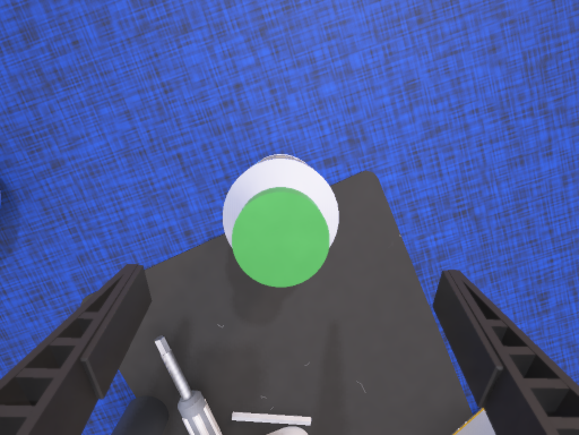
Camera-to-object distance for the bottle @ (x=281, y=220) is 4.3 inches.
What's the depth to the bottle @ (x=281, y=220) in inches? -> 4.3 inches
